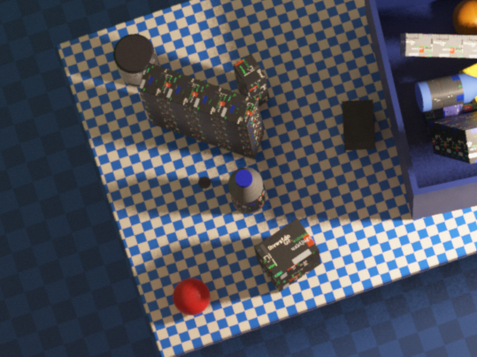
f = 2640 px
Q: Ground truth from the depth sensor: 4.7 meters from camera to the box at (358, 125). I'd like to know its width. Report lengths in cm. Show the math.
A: Depth = 470.0 cm (given)
Opposite edges: (343, 125), (374, 124)
Size in the image = √((374 − 343)² + (125 − 124)²) = 31 px
True size = depth × size in the image ÷ focal length = 470.0 × 31 ÷ 2640 = 5.5 cm
